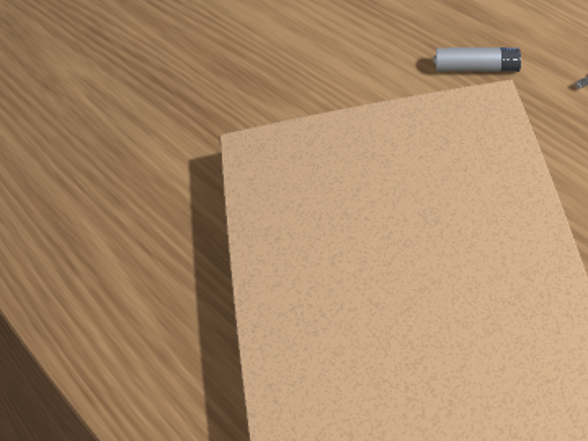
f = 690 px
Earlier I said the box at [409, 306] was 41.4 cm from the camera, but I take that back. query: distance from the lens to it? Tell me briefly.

The box at [409, 306] sits about 29.8 cm away.

